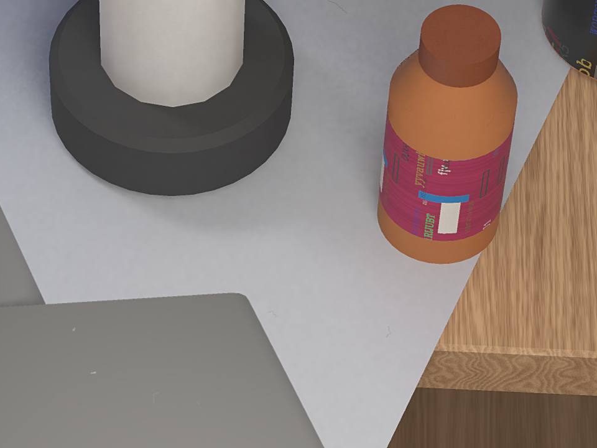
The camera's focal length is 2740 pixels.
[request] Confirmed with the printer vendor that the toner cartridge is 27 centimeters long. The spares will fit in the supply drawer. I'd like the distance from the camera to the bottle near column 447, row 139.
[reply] Around 102.9 centimeters.
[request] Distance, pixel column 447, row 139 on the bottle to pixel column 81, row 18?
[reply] approx 17.6 centimeters
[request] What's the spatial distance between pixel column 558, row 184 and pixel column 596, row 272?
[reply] That's roughly 4.6 centimeters.
